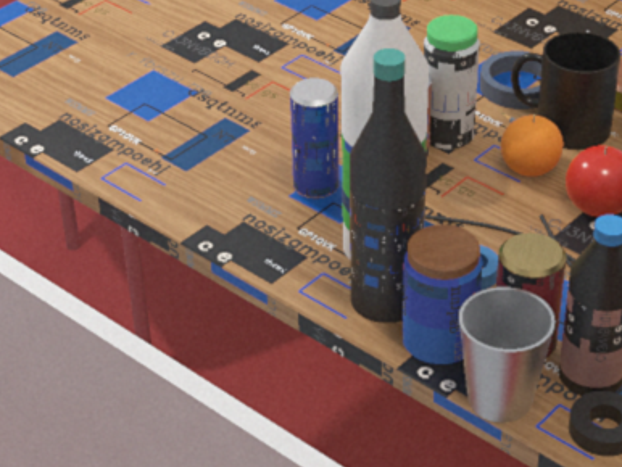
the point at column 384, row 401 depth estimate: 2.75 metres
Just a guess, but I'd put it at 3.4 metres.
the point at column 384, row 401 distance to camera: 2.75 metres
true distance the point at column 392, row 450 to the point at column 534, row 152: 1.03 metres
